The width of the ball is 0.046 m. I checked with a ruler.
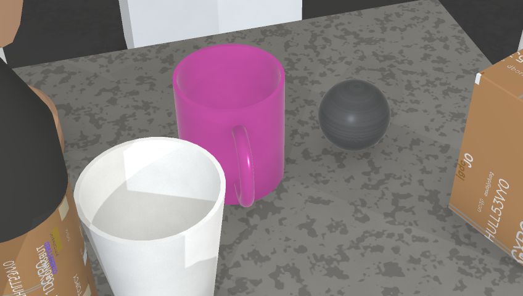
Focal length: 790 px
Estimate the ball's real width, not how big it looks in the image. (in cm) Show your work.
True size ≈ 4.6 cm, as given
Answer: 4.6 cm
